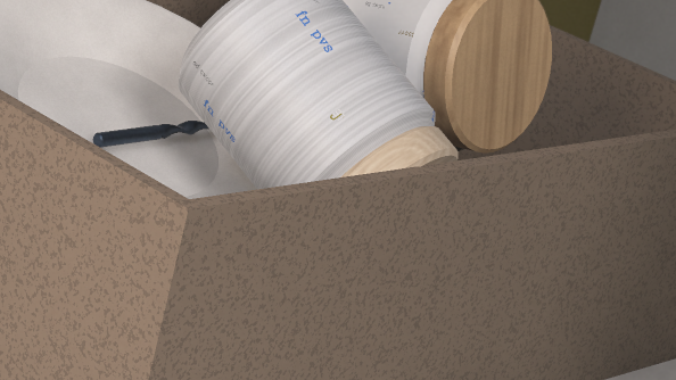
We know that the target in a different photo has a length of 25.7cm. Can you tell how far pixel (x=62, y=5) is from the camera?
The depth is 88.9cm.

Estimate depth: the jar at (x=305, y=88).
Roughly 77.8cm.

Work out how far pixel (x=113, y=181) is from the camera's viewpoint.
69.7cm or so.

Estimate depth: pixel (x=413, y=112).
Approximately 78.5cm.

